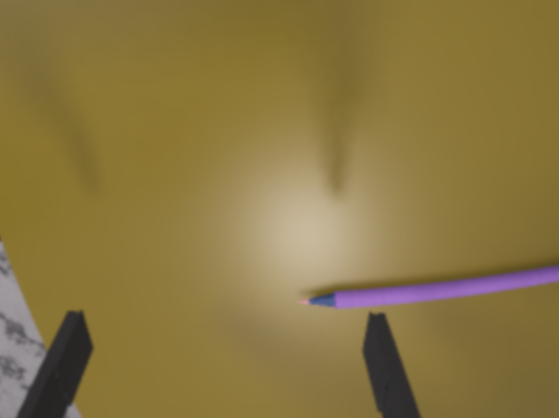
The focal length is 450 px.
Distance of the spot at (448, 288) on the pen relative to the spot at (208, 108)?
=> 126 mm
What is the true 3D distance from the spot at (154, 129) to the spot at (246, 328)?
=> 98 mm
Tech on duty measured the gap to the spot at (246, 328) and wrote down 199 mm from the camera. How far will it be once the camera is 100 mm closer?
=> 99 mm
